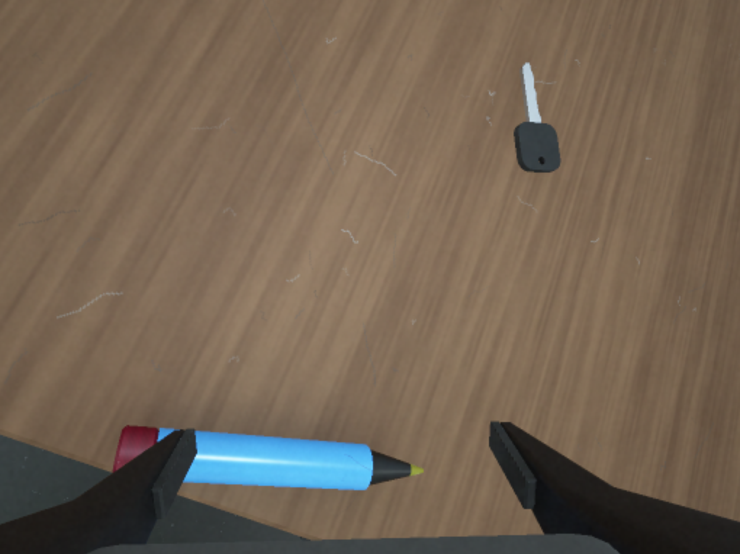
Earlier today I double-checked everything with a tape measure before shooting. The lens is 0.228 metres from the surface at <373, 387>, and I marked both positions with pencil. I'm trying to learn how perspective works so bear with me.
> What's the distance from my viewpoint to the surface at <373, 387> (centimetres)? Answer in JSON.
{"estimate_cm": 22.8}
